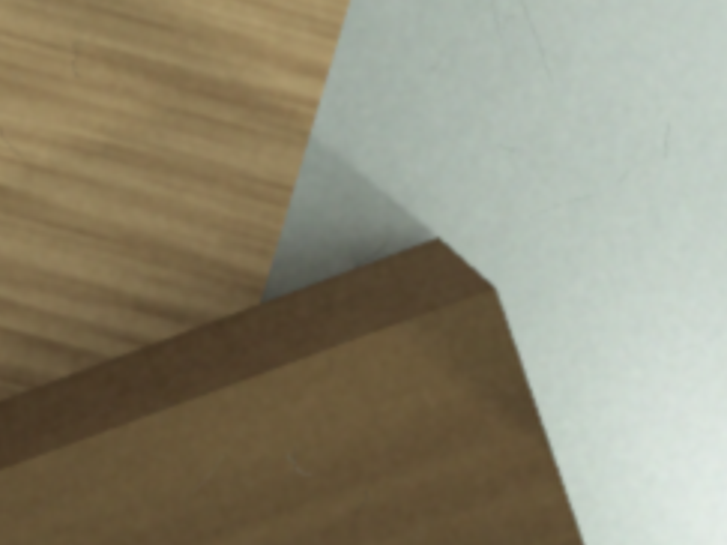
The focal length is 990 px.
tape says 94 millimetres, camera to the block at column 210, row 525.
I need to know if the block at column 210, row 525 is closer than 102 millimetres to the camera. Yes.
